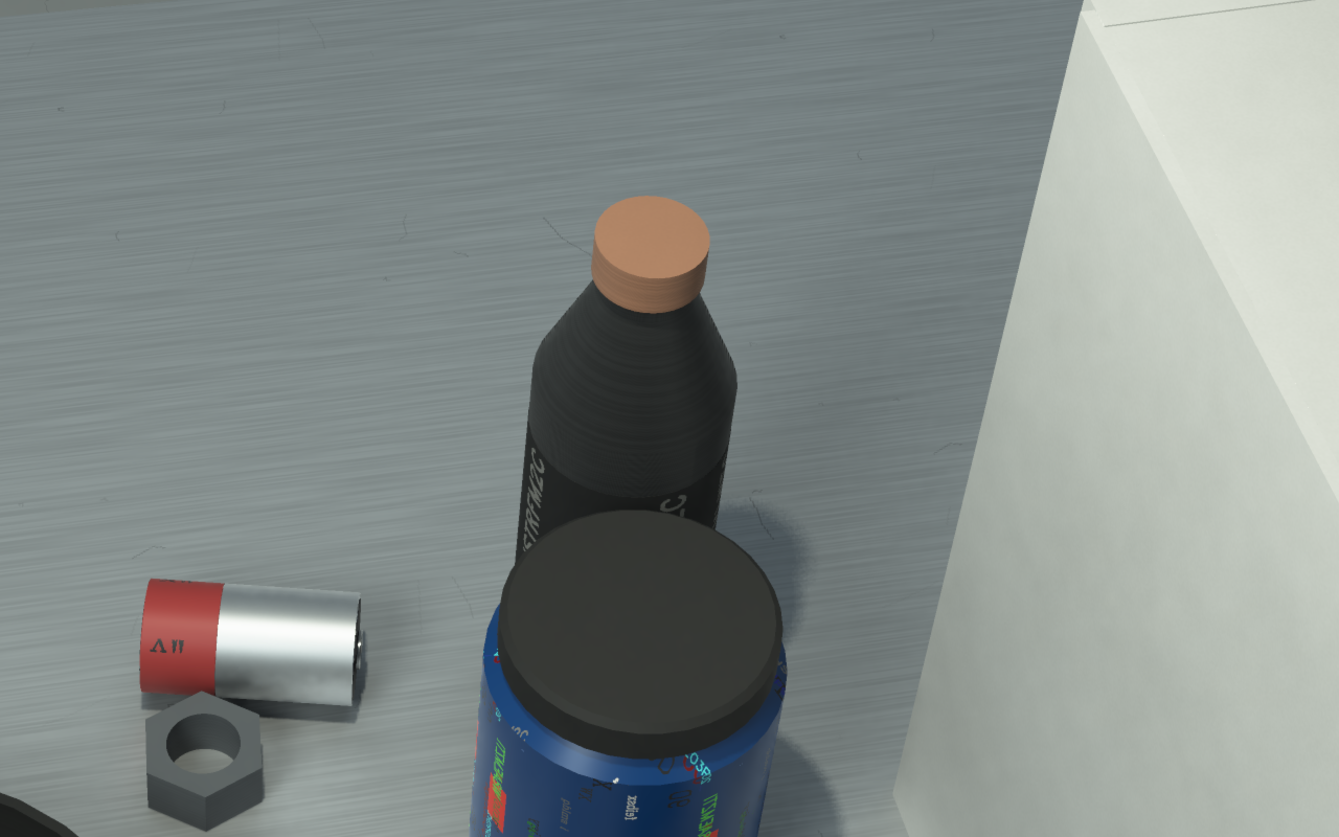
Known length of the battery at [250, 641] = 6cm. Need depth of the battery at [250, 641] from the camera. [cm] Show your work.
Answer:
Actual size ~ 6.0 cm (given)
Edges: (141, 634), (361, 649)
Apparent size = sqrt((361 - 141)**2 + (649 - 634)**2) = 221 px
Focal length ~ 3400 px
Depth = focal length * actual size / apparent size = 3400 * 6.0 / 221 = 92.3 cm
